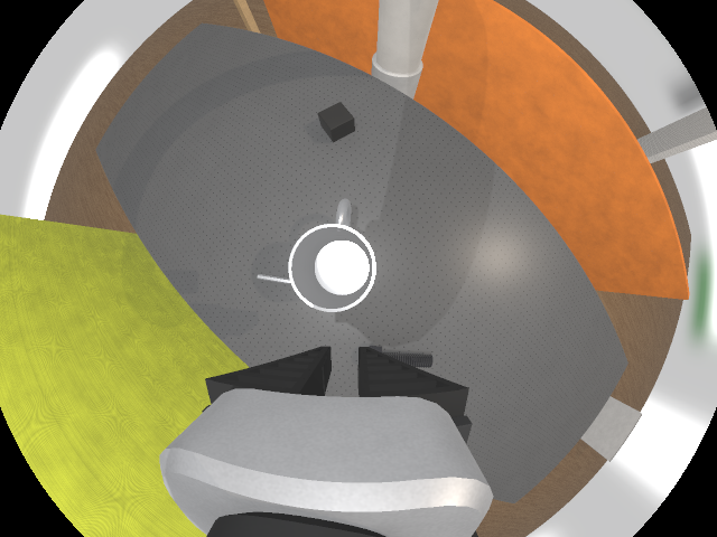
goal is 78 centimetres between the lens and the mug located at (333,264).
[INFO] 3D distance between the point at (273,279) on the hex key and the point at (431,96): 64.5 centimetres
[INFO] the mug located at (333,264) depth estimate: 31.9 centimetres
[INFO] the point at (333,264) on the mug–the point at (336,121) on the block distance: 19.9 centimetres
